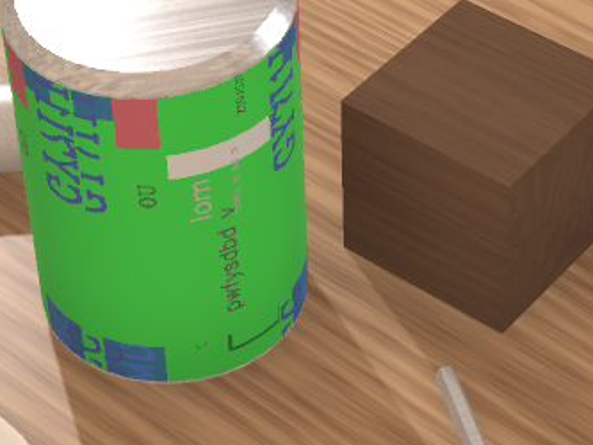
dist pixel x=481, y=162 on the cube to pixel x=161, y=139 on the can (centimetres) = 9
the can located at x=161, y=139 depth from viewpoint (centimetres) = 55
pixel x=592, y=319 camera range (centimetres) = 63
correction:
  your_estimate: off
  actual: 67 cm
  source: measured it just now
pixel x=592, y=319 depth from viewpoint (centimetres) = 67
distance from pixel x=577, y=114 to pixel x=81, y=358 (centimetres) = 16
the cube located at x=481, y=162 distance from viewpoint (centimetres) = 63
